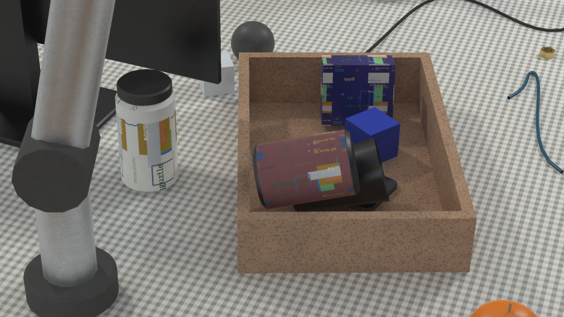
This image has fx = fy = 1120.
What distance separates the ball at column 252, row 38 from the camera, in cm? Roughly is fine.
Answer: roughly 161cm
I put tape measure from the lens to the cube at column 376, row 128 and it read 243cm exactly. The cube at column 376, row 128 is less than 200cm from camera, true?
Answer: no
